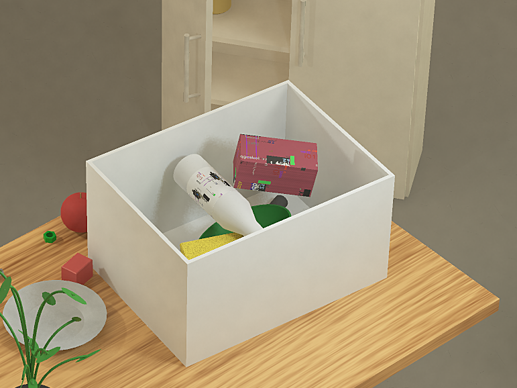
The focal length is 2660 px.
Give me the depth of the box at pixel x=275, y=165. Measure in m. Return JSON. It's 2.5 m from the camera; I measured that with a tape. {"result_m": 2.5}
